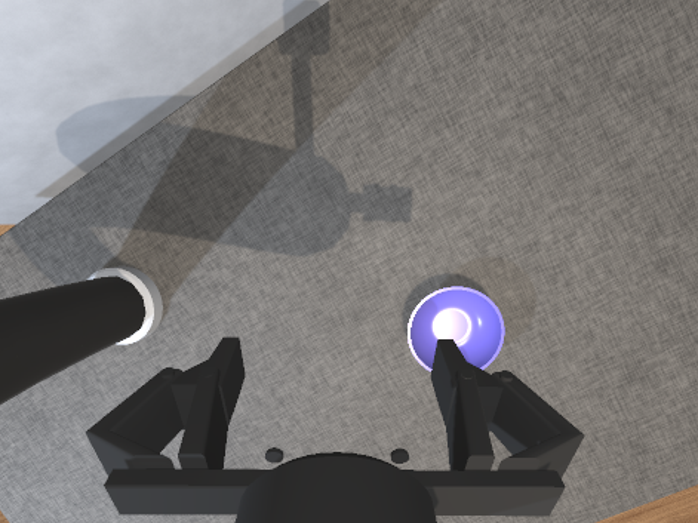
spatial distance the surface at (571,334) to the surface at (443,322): 13 centimeters
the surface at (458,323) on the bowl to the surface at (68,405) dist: 49 centimeters
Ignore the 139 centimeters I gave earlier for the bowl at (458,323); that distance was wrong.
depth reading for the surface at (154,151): 41 centimeters
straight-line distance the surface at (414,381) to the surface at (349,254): 16 centimeters
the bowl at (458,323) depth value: 40 centimeters
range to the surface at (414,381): 41 centimeters
